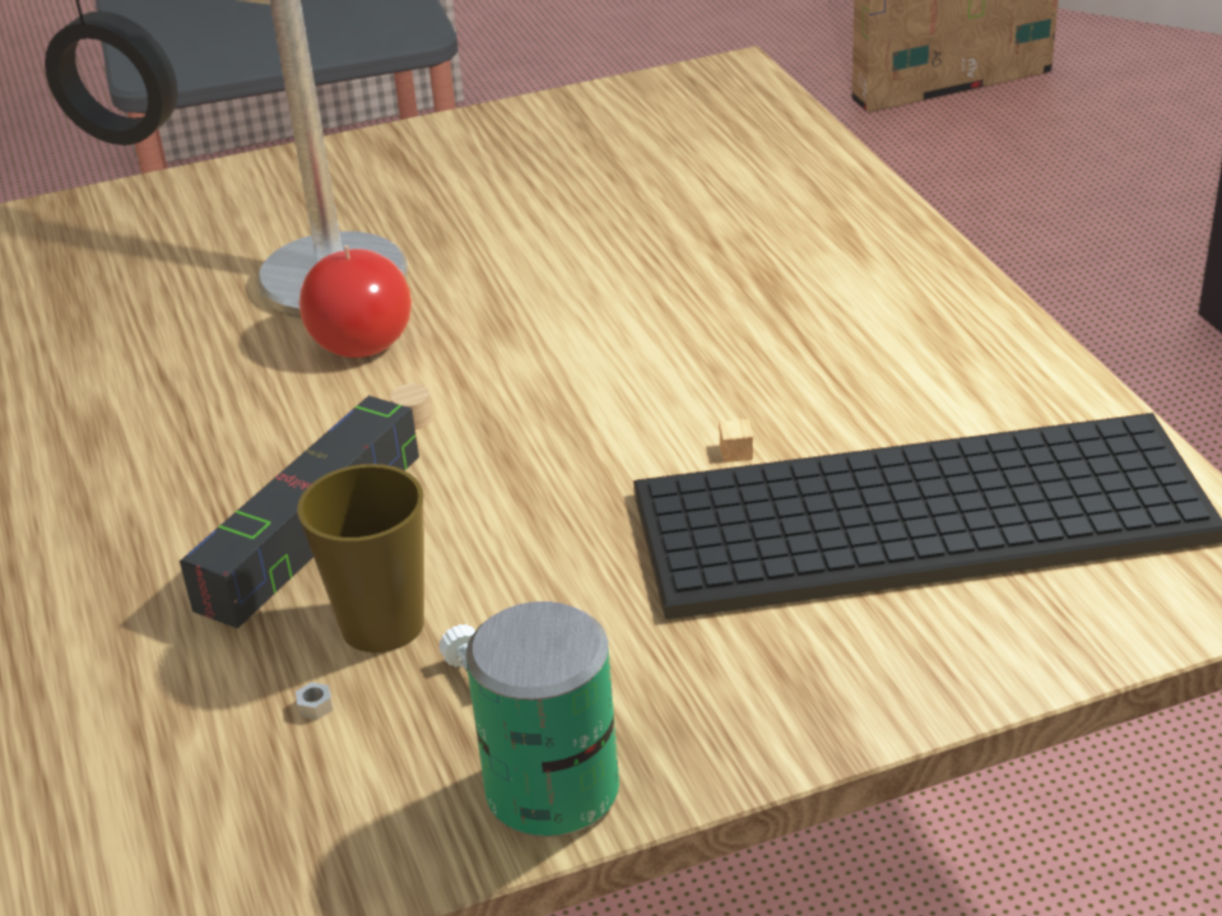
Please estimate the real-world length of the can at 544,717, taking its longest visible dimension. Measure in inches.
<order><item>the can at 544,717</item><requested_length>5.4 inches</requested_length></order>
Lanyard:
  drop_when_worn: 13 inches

4.9

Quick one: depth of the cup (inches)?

42.2

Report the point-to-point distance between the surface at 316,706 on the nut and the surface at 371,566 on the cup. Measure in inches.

3.4

